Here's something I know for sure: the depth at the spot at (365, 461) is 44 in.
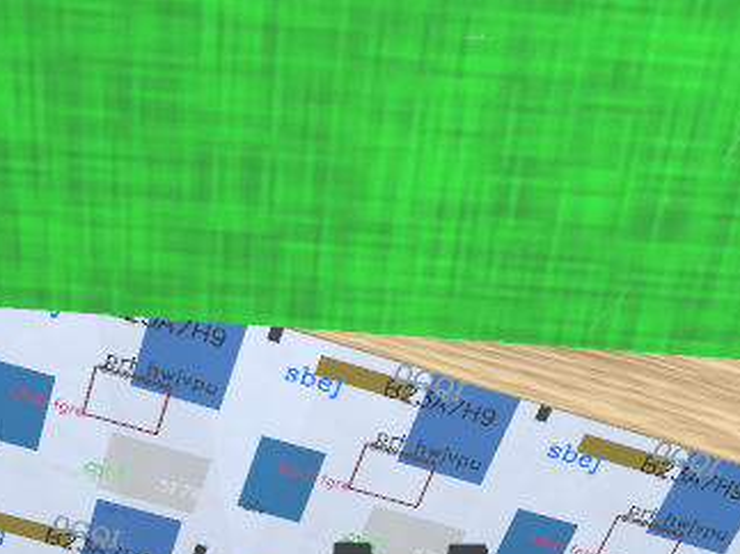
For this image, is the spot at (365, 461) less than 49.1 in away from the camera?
Yes.
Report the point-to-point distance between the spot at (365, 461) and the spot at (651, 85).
35.9 in.
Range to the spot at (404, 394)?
42.8 in.
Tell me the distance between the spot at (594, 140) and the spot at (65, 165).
5.6 in.
